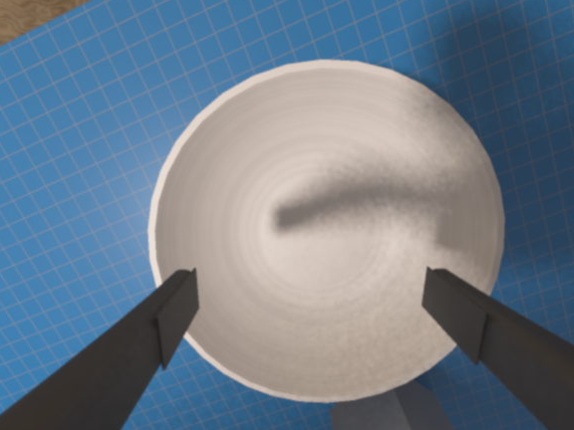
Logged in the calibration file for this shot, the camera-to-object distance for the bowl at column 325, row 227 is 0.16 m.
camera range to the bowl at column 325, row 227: 0.16 m
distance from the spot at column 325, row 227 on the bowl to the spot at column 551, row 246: 0.14 m
